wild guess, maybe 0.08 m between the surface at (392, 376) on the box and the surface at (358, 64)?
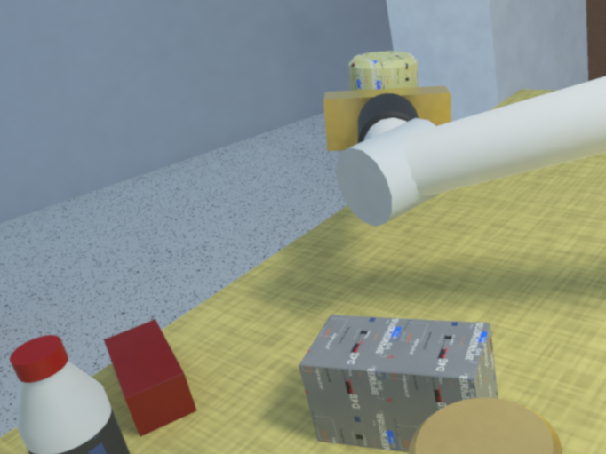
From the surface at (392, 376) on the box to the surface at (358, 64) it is 0.388 m.
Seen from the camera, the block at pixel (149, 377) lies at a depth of 0.57 m.
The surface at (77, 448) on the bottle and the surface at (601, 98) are 0.396 m apart.
